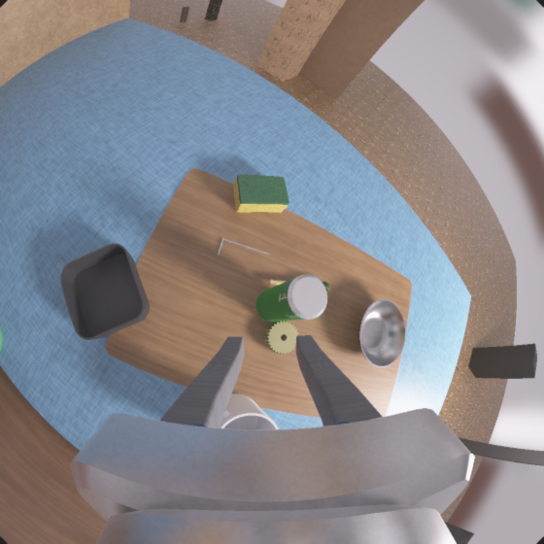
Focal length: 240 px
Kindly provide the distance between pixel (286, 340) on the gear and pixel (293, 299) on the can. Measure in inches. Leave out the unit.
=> 5.3
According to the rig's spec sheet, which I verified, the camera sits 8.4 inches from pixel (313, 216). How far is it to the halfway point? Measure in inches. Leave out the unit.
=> 4.2
